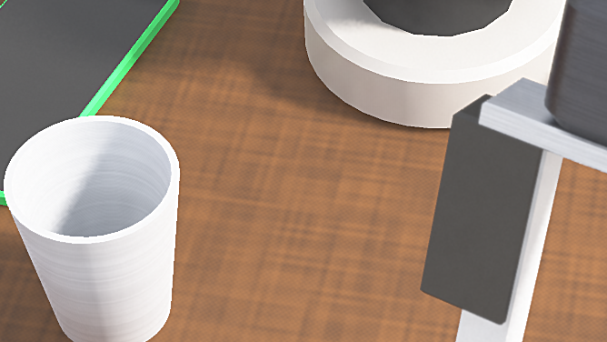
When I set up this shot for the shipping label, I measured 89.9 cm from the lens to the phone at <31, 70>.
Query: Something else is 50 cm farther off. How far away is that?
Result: Going by the figure you gave, it's 139.9 cm.
